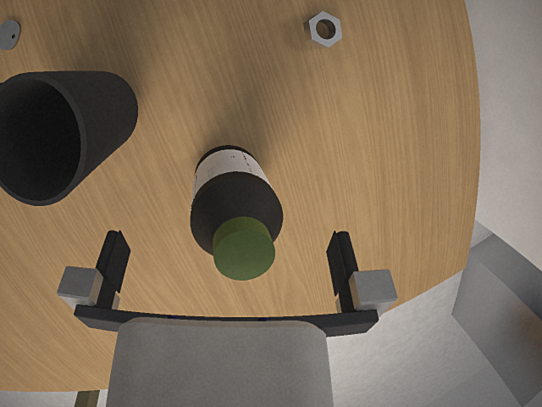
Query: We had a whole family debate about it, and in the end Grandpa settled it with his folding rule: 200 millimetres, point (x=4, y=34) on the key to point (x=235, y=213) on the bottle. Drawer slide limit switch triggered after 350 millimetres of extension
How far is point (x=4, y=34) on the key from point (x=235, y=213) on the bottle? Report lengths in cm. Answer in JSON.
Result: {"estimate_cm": 20}
